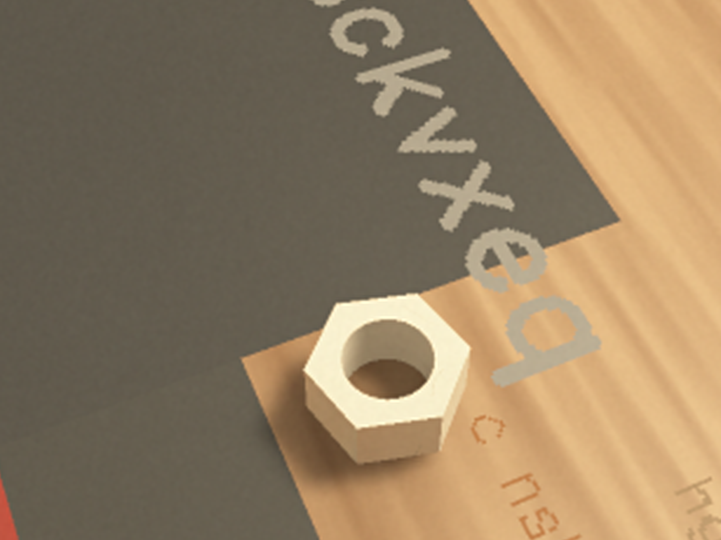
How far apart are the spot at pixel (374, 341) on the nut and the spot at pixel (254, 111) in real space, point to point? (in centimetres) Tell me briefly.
About 4.3 cm apart.

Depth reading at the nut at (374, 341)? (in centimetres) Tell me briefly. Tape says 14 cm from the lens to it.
14 cm, as you mentioned.

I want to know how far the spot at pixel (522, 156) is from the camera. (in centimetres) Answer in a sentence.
The camera is 16.1 cm from the spot at pixel (522, 156).

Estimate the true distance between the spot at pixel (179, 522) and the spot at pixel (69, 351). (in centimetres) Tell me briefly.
2.5 cm

